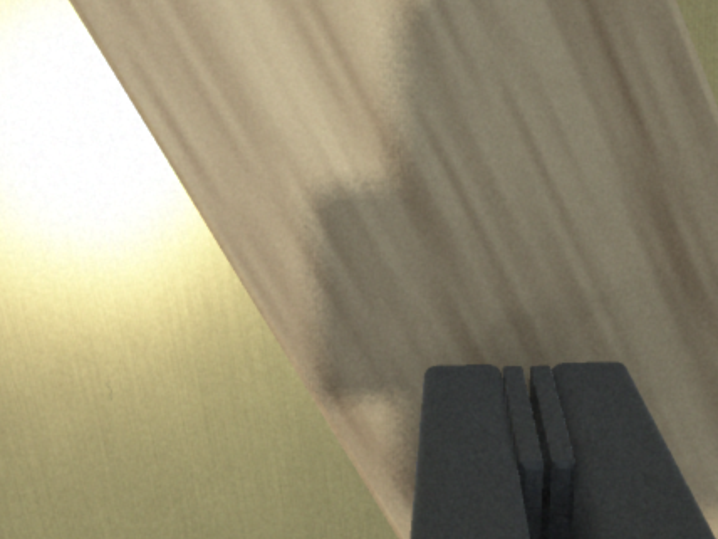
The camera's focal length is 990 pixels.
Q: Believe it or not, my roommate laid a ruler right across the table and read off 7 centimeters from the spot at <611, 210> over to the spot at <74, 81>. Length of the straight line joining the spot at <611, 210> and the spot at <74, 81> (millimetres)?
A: 70
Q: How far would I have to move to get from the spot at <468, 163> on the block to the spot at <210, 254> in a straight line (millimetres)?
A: 60
